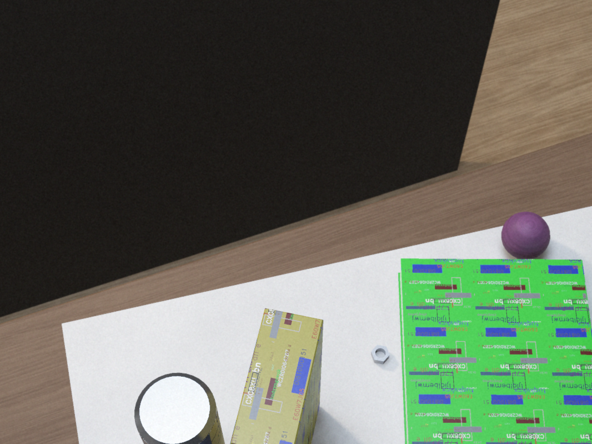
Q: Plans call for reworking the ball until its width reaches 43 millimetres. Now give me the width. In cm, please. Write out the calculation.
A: Distance from the camera ≈ 84.5 cm
Opposite edges: (501, 235), (550, 235)
Apparent size = 550 - 501 = 49 px
Focal length ≈ 1040 px
Real size = distance from the camera * apparent size / focal length = 84.5 * 49 / 1040 = 4.0 cm
